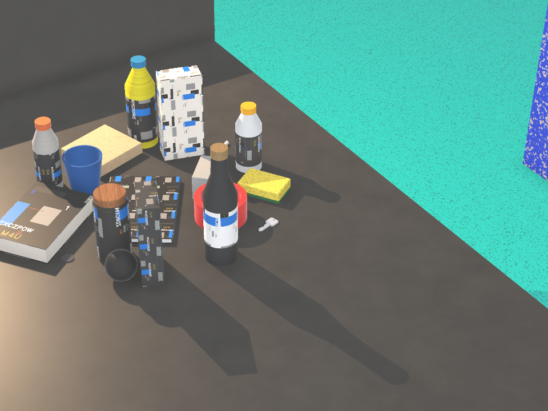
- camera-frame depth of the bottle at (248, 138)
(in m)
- ~2.3 meters
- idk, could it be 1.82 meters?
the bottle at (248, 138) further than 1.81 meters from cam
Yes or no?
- Yes
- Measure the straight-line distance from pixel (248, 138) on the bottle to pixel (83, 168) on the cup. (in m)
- ~0.32 meters
